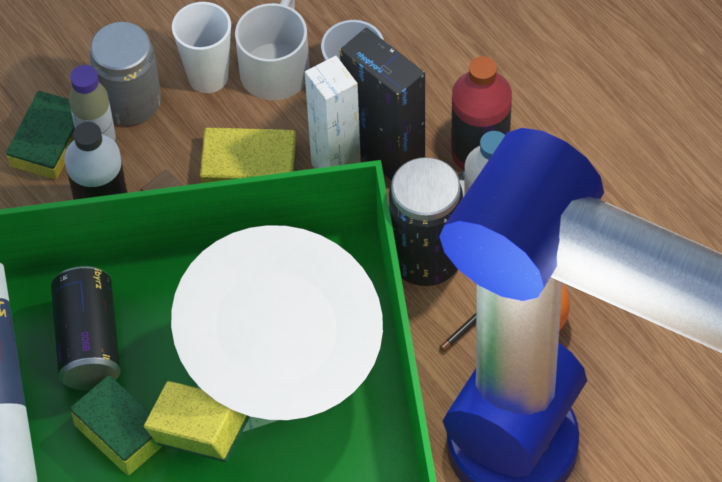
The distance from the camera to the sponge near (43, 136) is 9.1 feet.
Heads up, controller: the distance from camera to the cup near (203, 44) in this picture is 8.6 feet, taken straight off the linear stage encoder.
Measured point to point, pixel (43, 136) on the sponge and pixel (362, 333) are 1.5 feet apart.
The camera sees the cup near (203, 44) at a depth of 8.6 feet.
